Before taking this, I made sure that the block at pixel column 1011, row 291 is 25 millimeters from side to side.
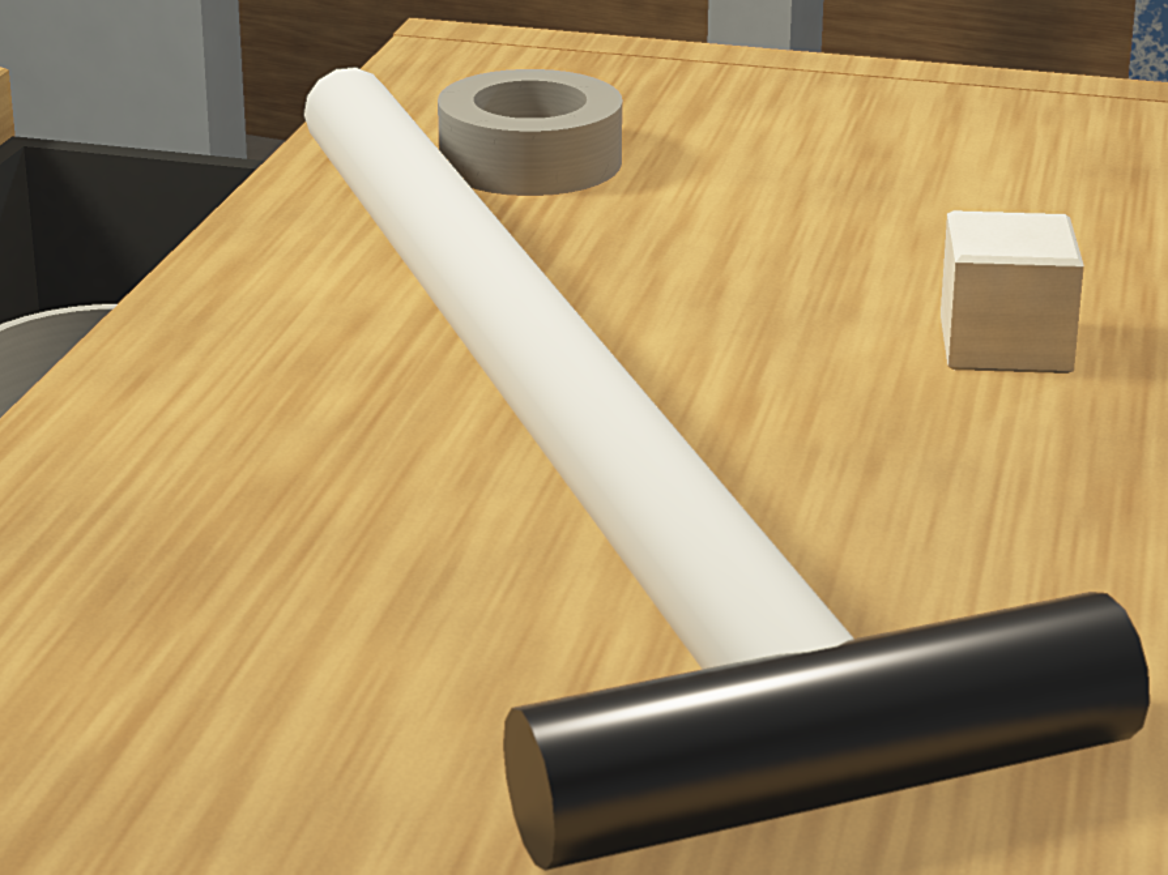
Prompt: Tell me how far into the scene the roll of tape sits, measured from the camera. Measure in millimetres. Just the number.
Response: 527

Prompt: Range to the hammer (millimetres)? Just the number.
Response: 351

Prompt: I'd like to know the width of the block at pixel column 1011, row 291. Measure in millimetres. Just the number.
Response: 25

